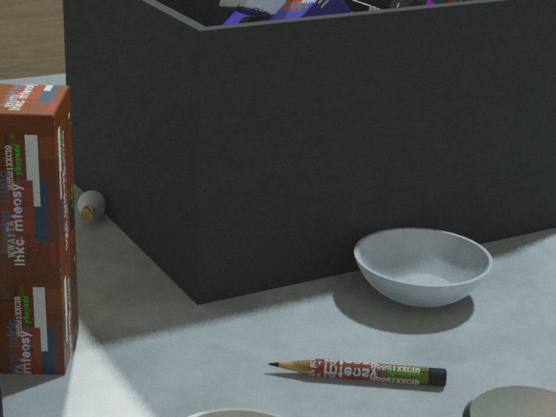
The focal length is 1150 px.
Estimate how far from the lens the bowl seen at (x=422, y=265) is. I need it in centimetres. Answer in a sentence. Seen from the camera, the bowl seen at (x=422, y=265) lies at a depth of 96.5 cm.
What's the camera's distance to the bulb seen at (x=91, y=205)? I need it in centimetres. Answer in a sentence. The depth of the bulb seen at (x=91, y=205) is 103.4 cm.
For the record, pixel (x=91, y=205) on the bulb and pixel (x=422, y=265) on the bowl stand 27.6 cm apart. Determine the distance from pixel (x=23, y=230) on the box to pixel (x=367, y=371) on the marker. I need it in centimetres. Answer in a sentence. Measured point to point, pixel (x=23, y=230) on the box and pixel (x=367, y=371) on the marker are 23.2 cm apart.
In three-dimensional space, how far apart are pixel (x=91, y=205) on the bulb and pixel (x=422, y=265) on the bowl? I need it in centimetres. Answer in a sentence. The distance from pixel (x=91, y=205) on the bulb to pixel (x=422, y=265) on the bowl is 27.6 cm.
